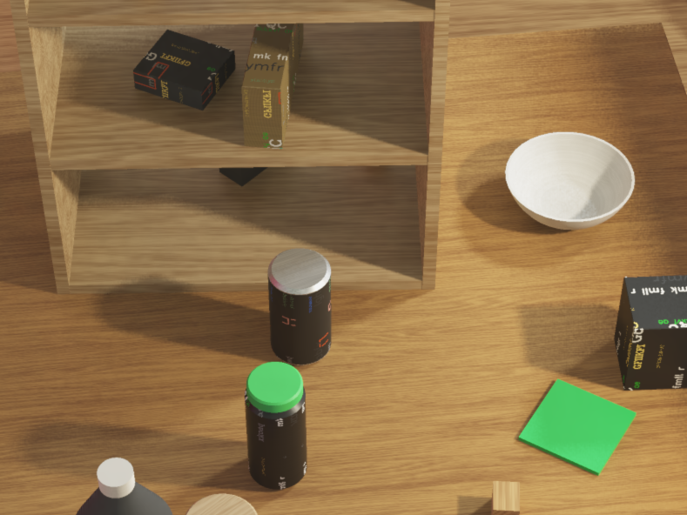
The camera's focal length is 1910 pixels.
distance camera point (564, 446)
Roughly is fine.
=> 2m
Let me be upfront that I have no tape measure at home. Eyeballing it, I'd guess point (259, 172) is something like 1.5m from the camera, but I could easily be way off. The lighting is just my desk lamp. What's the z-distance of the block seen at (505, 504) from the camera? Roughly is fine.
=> 1.9m
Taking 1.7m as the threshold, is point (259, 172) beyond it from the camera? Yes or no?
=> yes
